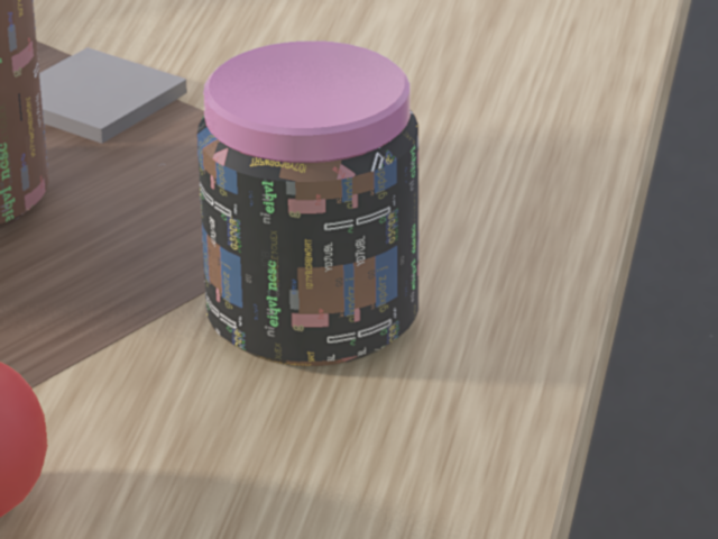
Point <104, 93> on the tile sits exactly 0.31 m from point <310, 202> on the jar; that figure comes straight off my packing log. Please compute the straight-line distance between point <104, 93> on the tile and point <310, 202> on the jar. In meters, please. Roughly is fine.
0.31 m
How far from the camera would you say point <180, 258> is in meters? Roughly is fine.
1.28 m
